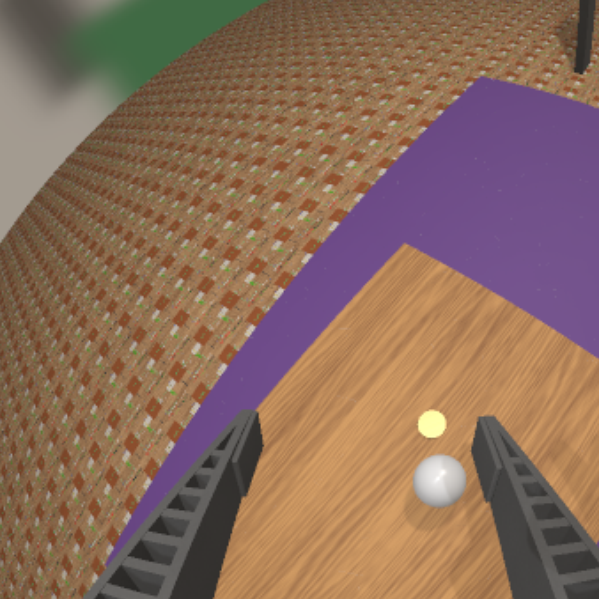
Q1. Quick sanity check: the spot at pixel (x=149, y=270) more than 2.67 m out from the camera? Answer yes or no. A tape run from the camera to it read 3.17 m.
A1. yes

